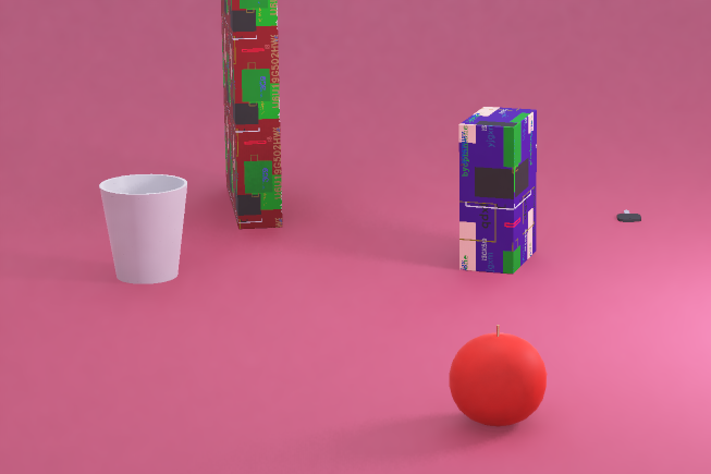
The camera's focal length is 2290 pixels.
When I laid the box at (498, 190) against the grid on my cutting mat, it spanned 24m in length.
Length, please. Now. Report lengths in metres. Roughly 0.18m. The 24m figure must have the wrong number or unit.
